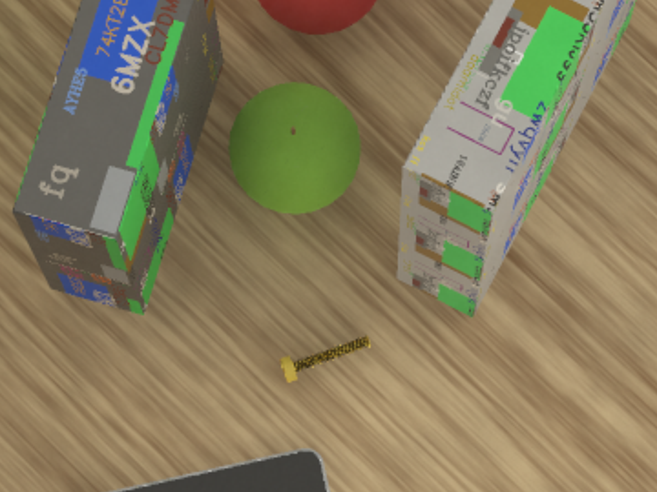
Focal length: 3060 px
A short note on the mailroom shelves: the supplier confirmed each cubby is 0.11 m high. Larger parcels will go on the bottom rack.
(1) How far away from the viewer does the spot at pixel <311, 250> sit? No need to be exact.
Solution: 1.9 m
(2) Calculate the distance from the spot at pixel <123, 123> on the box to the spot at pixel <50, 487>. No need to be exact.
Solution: 0.3 m
